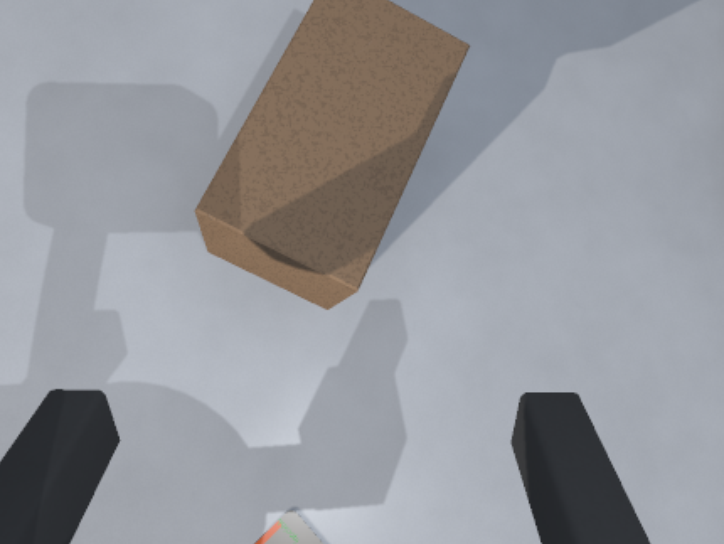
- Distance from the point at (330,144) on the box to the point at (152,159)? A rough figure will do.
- About 0.09m.
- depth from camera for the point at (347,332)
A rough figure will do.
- About 0.23m.
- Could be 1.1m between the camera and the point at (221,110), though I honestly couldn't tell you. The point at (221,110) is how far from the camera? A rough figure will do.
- About 0.24m.
